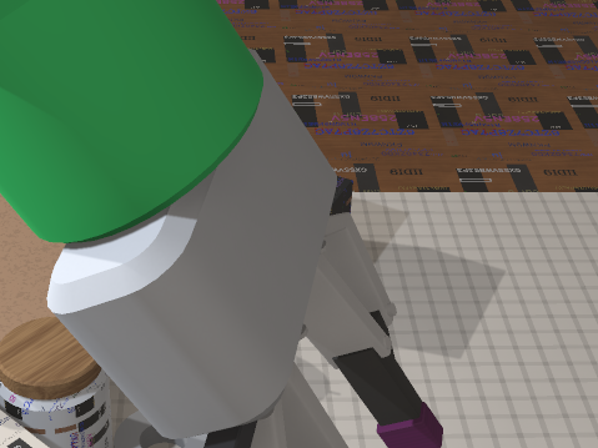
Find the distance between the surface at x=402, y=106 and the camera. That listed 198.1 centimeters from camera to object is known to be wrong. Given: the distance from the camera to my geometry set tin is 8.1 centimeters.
255.4 centimeters
